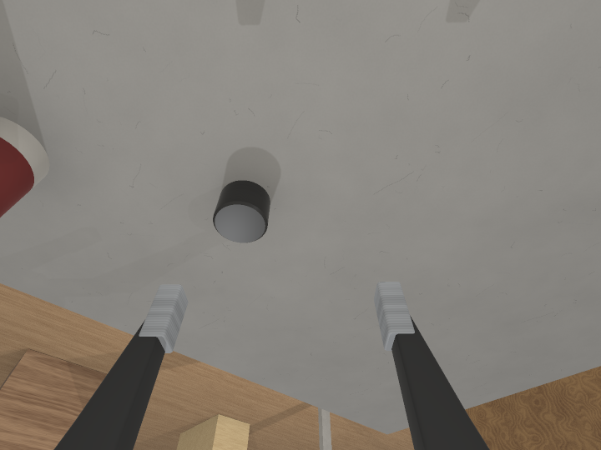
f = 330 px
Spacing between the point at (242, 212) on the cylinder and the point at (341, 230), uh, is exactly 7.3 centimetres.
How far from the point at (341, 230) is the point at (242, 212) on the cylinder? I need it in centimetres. 7.3 centimetres
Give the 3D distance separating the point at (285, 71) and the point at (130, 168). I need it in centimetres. 10.6 centimetres
